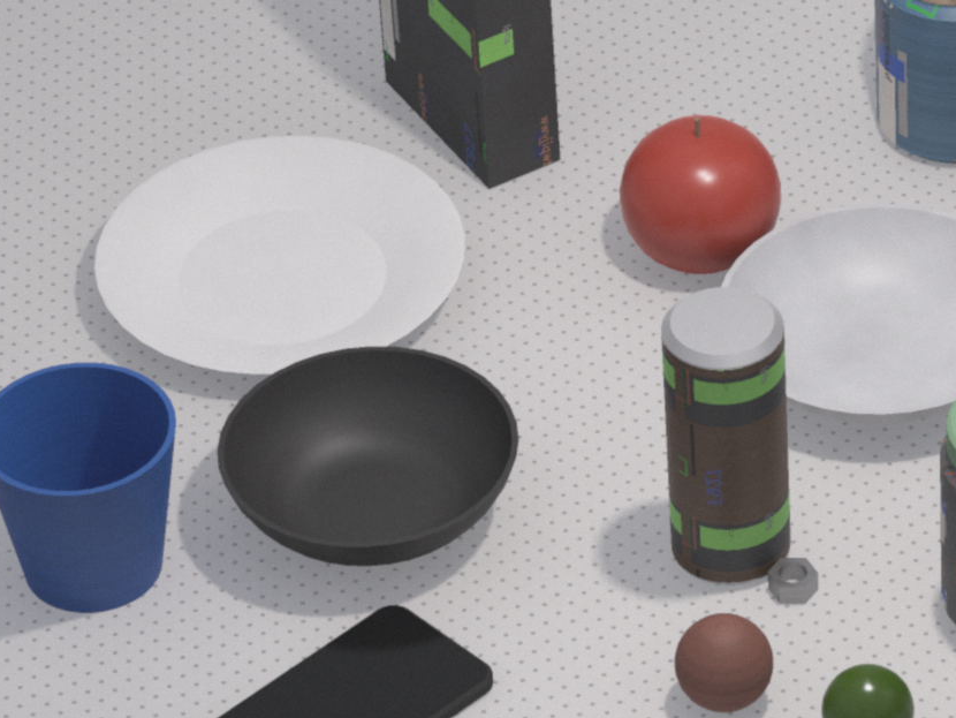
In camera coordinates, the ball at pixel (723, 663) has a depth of 2.7 metres.
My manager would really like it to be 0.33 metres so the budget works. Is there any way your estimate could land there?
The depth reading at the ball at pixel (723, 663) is 2.7 metres.
